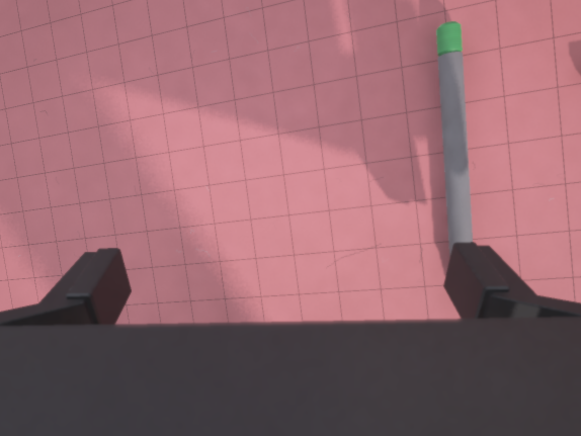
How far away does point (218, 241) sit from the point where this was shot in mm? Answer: About 157 millimeters.
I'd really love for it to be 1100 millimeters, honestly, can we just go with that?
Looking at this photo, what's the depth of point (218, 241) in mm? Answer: I'd estimate 157 millimeters.
